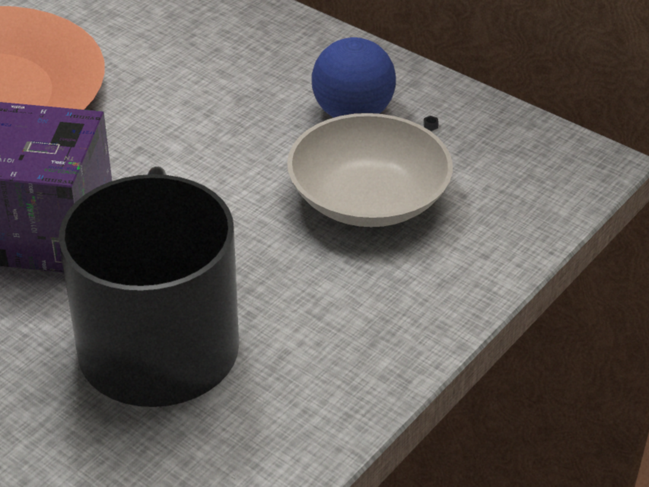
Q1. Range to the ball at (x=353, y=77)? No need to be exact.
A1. Approx. 90 centimetres.

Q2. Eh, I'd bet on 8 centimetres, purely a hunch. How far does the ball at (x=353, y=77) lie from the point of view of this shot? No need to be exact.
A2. Approx. 90 centimetres.

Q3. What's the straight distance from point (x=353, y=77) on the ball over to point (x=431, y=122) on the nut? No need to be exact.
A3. Approx. 7 centimetres.

